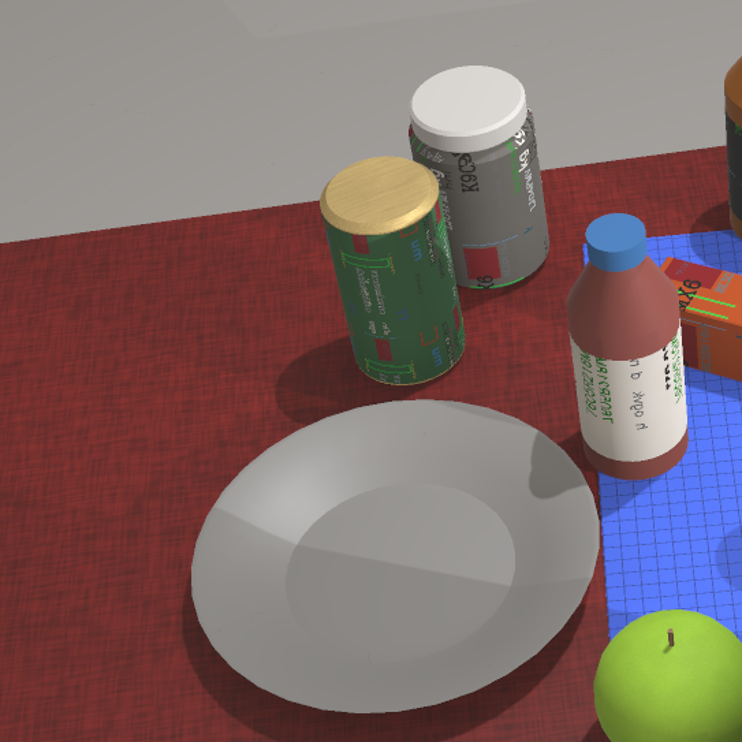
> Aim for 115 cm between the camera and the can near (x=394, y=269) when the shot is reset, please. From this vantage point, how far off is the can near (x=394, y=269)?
107.4 cm
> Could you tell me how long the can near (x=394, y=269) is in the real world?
13.2 cm
